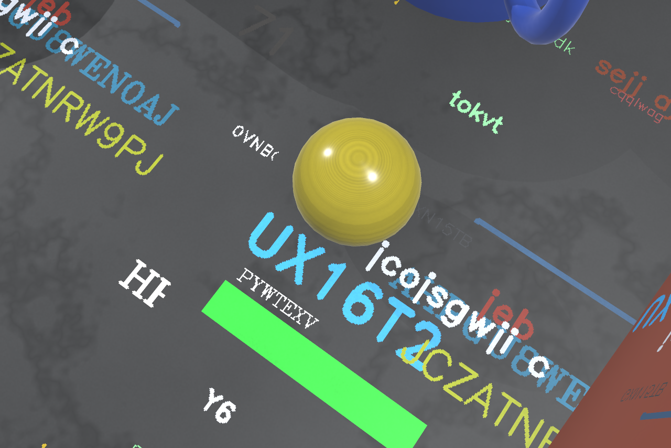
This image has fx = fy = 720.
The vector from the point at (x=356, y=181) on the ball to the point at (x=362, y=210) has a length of 0.9 cm.
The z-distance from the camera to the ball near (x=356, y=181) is 20.4 cm.
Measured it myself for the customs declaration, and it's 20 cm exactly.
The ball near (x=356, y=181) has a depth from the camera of 20 cm.
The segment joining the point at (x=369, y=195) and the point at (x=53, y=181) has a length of 11.1 cm.
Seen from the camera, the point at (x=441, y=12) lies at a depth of 25.7 cm.
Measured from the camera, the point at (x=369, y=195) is 20.1 cm away.
